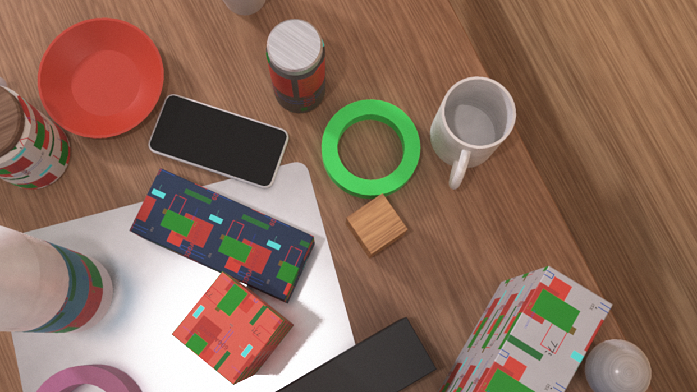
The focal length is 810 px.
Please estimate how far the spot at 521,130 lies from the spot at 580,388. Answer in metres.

Roughly 0.414 m

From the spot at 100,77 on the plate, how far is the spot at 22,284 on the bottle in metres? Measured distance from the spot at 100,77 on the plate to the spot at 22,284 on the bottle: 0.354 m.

0.354 m

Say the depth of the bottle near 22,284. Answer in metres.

Roughly 0.656 m

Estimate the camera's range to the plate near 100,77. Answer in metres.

Roughly 0.941 m

